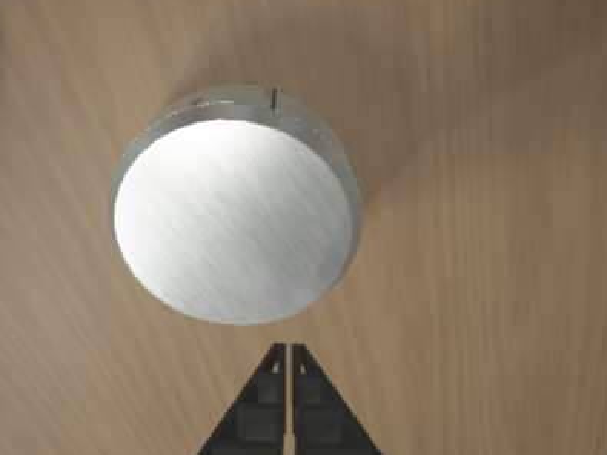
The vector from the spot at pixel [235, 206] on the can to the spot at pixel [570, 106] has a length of 5 in.
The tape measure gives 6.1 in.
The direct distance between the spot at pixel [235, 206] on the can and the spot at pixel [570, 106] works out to 6.1 in.
